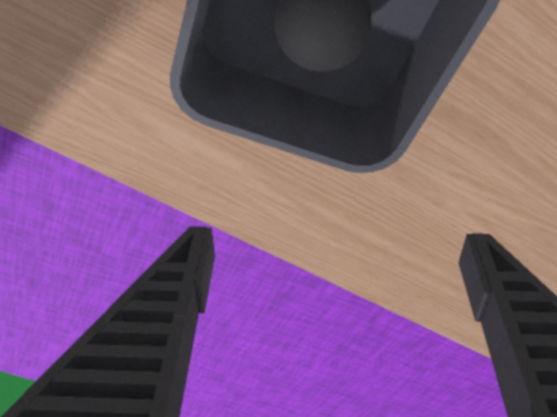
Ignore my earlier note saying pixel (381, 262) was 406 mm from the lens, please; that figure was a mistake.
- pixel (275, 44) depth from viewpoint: 266 mm
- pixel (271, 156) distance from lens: 320 mm
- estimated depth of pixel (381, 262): 375 mm
